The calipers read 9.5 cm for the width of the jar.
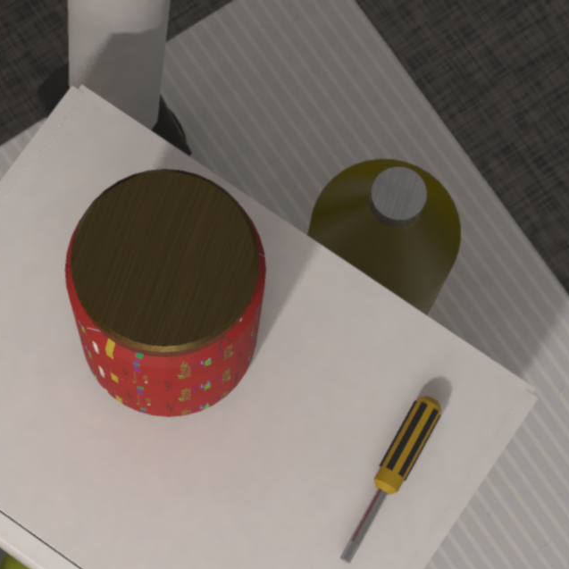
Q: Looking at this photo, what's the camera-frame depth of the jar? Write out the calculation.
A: True span = 9.5 cm (your figure)
Edges: (74, 317), (265, 266)
Span in pixels = √((265 - 74)² + (317 - 266)²) = 198 px
Focal length ≈ 1970 px
Depth = focal length · true span / span in pixels = 1970 · 9.5 / 198 = 94.5 cm
